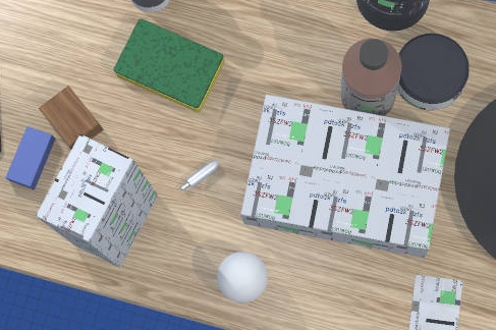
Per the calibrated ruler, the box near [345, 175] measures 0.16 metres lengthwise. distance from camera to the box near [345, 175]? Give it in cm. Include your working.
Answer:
Physical size = 16.0 cm (given)
Edge pixels: (253, 158), (438, 193)
Size in pixels = sqrt((438 - 253)^2 + (193 - 158)^2) = 188 px
Focal length: about 1120 px
Depth = focal length * physical size / size in pixels = 1120 * 16.0 / 188 = 95.3 cm
